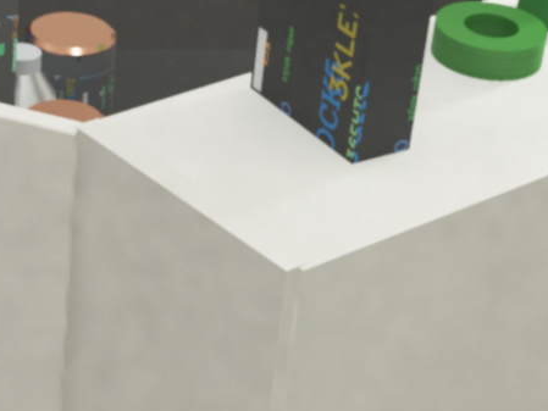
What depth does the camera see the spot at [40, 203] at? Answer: around 109 cm
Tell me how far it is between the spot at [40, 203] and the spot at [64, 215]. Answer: around 1.4 cm
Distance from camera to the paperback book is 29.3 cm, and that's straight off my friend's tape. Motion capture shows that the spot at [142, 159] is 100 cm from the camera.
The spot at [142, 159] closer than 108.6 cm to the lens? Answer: yes
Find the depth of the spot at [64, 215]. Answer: around 104.1 cm
